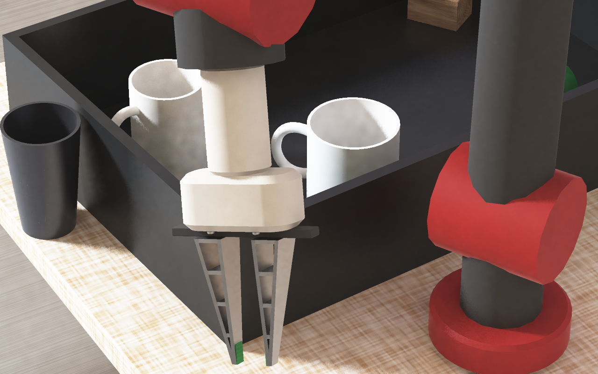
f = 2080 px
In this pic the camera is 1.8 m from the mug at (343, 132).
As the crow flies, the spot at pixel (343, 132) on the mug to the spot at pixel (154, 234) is 0.21 m.
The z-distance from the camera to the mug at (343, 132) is 1.8 m.
